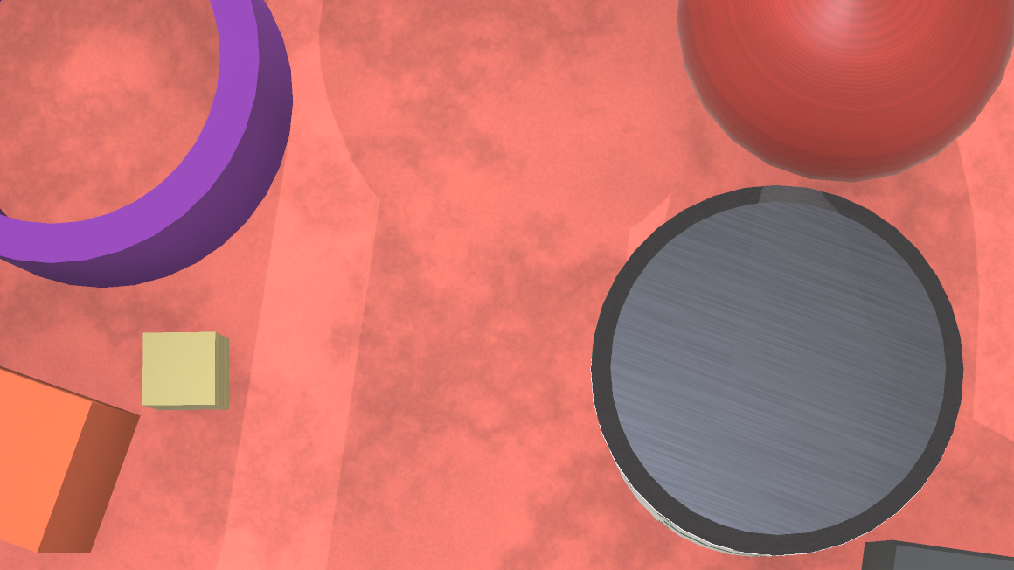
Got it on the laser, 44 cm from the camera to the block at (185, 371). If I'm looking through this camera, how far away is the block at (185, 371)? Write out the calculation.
Distance from the camera = 44.0 cm (given)
So the depth is 44.0 cm.
